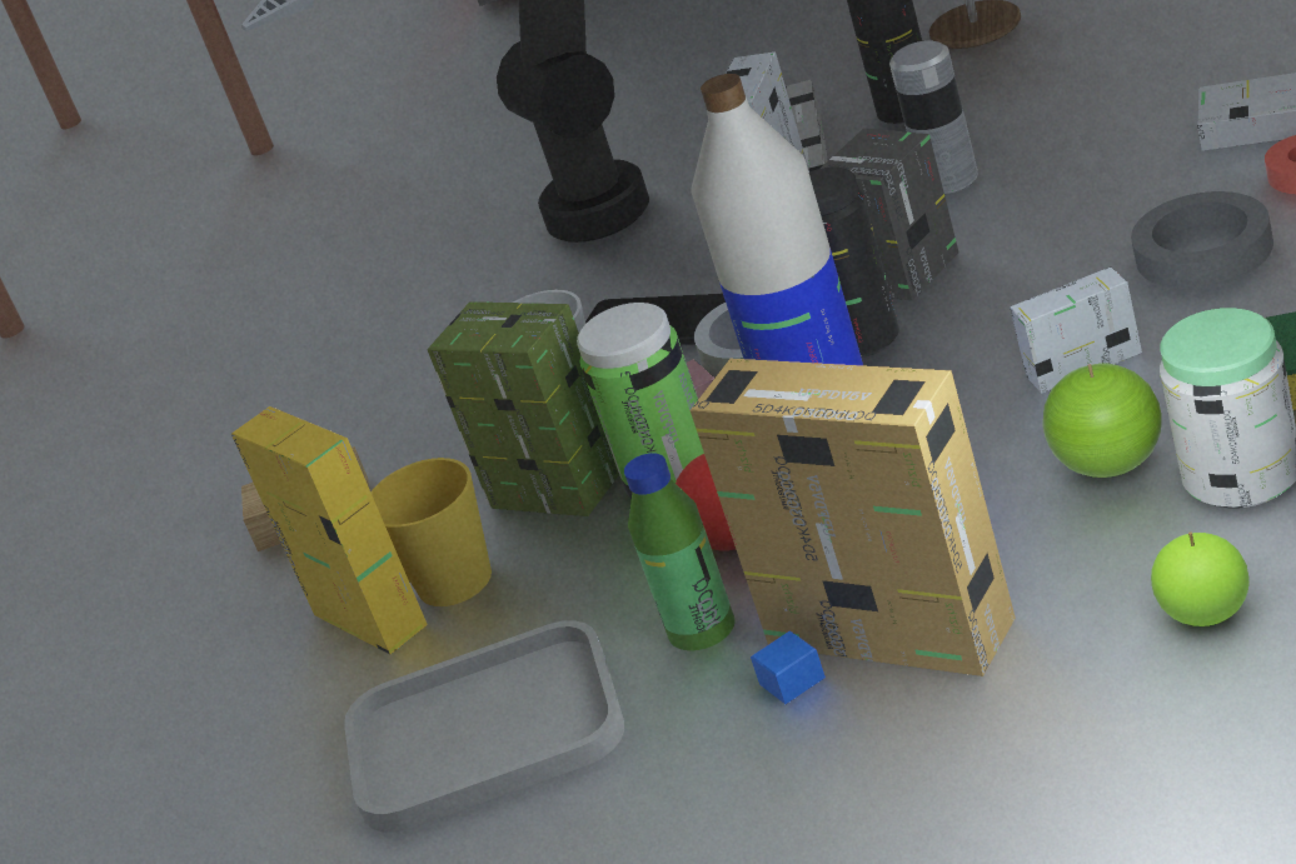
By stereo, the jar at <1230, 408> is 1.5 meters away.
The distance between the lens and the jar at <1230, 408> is 1.5 meters.
